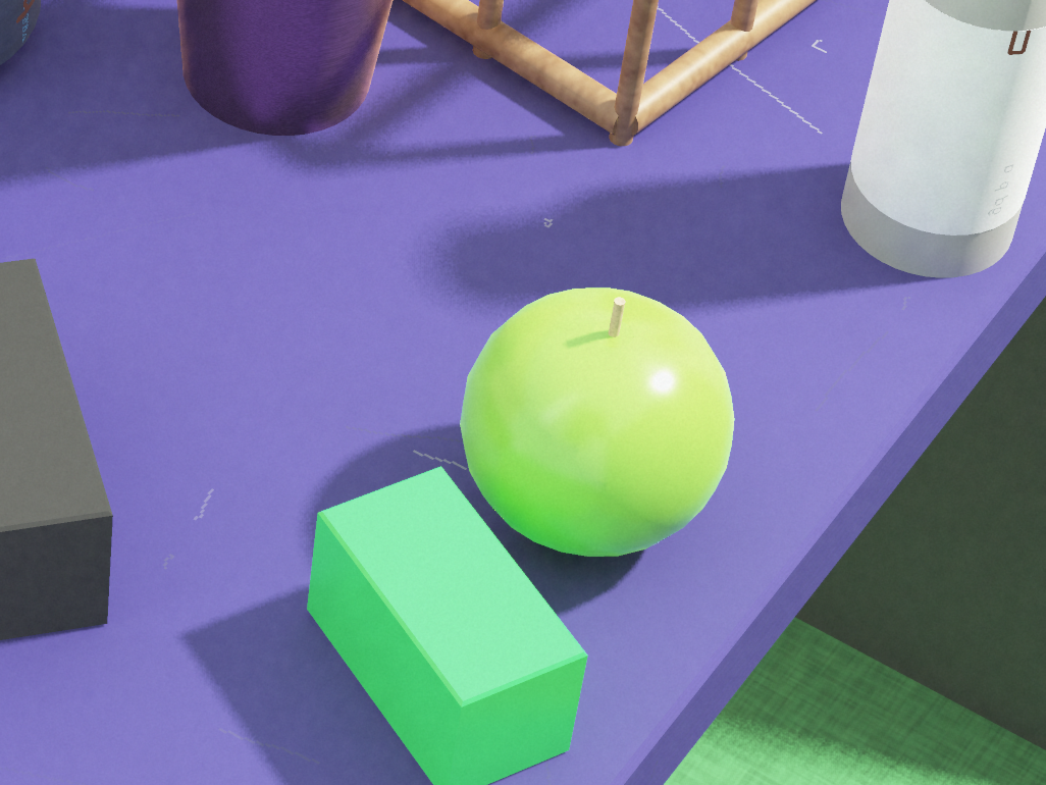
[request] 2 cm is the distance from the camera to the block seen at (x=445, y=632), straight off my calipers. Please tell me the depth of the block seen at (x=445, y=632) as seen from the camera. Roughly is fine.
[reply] I think there's been a mix-up: it looks like 79 cm, not 2 cm.
